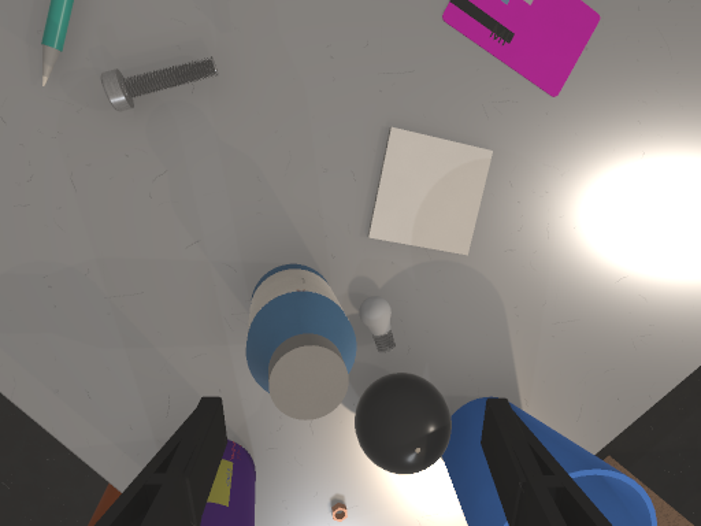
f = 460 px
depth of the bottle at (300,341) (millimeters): 173
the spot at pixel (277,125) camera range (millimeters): 252
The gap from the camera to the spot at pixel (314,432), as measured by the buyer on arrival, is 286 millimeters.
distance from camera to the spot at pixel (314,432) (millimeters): 286
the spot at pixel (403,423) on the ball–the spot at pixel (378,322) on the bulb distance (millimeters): 56
